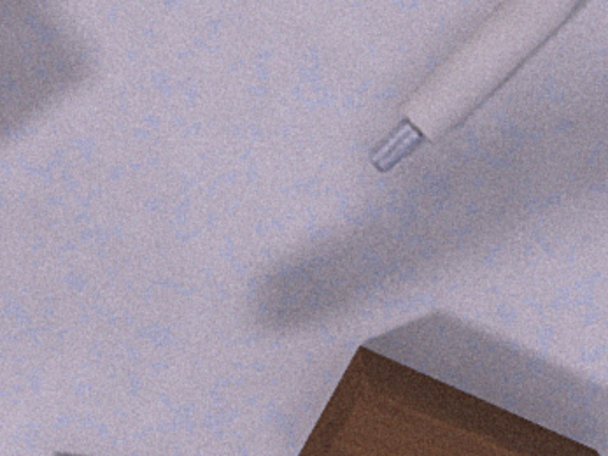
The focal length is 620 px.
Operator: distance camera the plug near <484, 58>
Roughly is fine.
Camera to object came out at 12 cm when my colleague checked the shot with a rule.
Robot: 12 cm.
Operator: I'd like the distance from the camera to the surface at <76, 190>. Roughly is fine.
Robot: ~14 cm.
